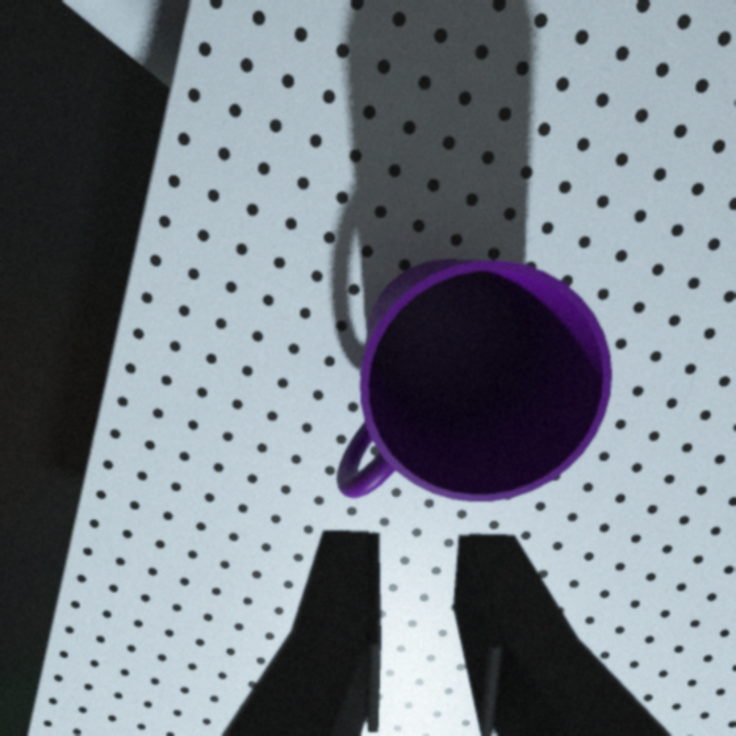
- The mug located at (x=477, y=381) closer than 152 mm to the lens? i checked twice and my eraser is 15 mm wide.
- no
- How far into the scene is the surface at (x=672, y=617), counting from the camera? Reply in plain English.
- Looks like 292 mm.
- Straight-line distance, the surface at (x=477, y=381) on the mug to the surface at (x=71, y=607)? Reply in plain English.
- ~300 mm
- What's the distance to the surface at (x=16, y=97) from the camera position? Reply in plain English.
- Estimated at 997 mm.
